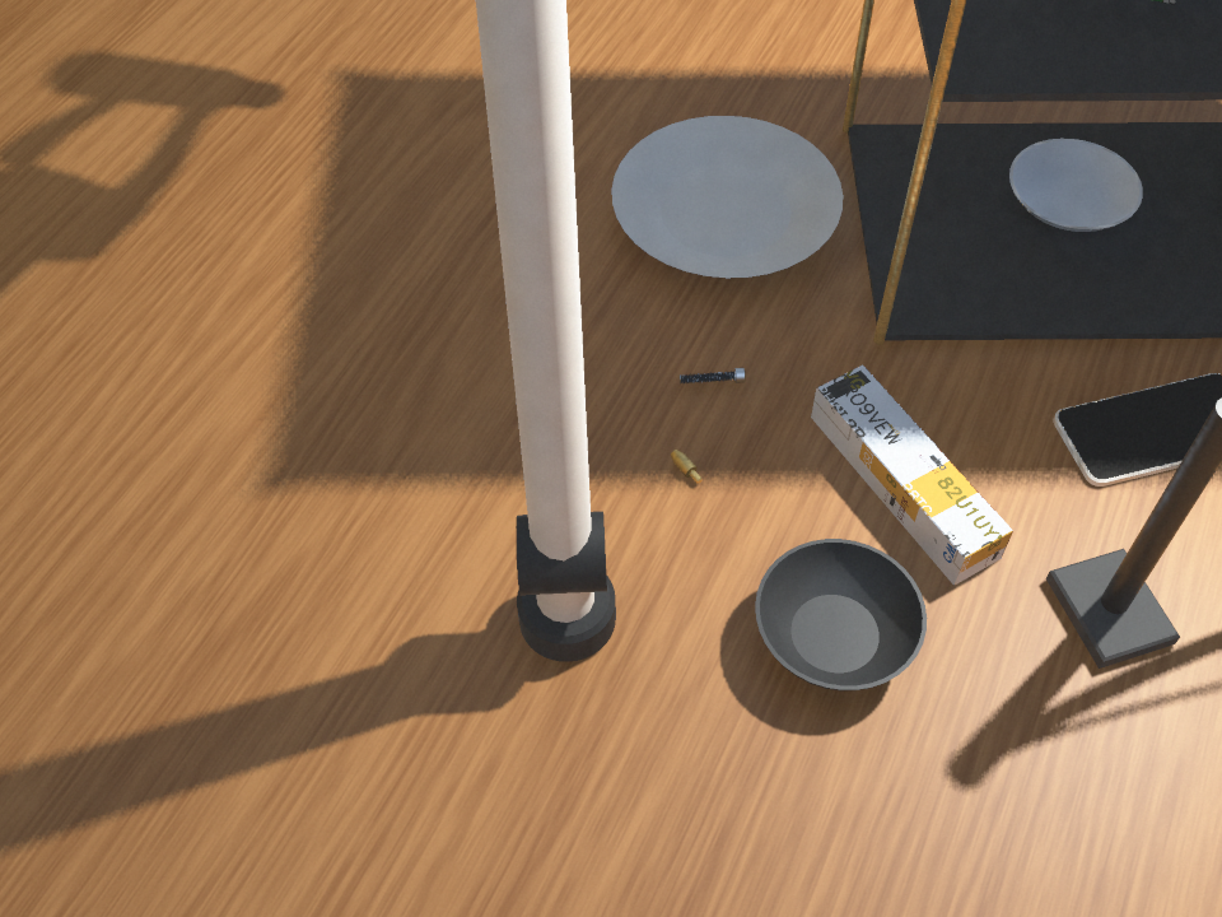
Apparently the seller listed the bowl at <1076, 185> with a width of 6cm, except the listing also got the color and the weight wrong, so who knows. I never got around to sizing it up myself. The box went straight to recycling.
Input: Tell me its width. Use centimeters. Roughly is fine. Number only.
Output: 11
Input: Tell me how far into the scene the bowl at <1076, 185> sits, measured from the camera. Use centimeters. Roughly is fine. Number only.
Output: 118
